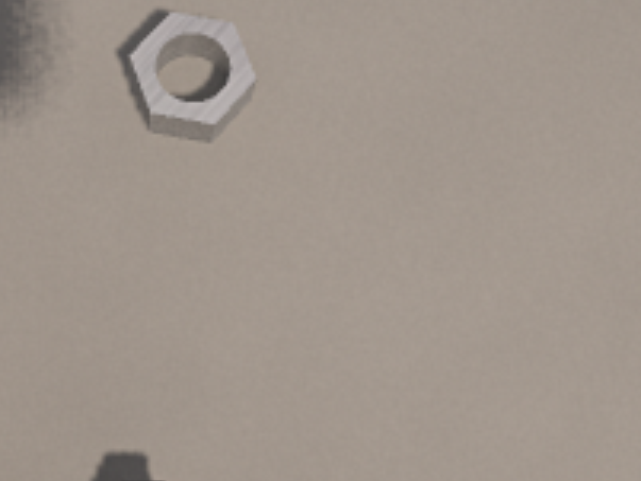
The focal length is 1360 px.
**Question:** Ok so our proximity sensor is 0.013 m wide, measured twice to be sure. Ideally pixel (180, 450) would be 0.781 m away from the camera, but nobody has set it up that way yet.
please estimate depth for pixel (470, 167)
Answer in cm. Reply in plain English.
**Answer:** About 16.3 centimeters from the camera.

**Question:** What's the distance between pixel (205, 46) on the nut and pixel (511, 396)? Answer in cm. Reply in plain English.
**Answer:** ~5.3 centimeters

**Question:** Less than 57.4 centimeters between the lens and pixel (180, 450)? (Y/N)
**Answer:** Y

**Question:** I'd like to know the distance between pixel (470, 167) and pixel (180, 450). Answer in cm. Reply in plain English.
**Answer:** Just about 4.7 centimeters.

